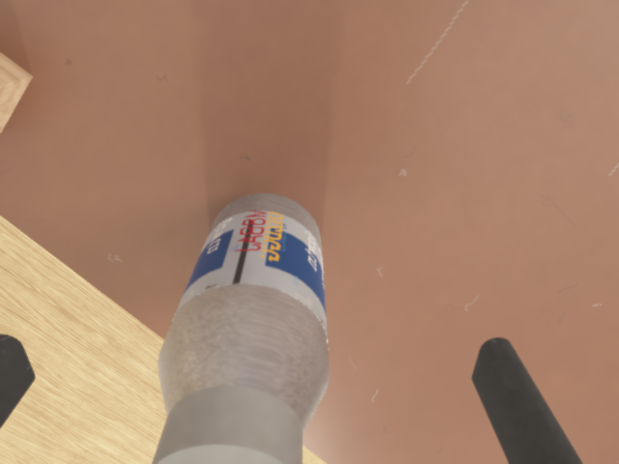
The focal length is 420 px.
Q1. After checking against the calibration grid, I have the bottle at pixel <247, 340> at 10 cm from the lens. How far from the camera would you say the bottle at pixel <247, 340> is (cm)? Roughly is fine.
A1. 10

